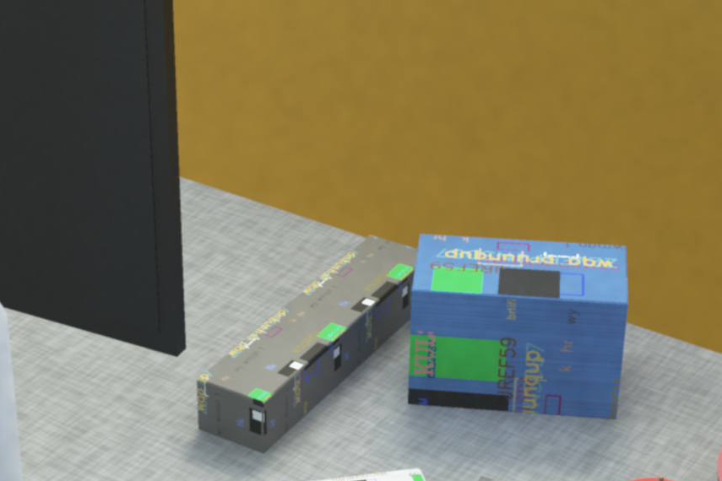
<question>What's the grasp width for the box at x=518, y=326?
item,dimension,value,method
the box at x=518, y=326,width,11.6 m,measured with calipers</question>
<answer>I think there's been a mix-up: it looks like 11.6 cm, not 11.6 m.</answer>
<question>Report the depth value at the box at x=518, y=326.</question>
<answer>approximately 105.4 cm</answer>
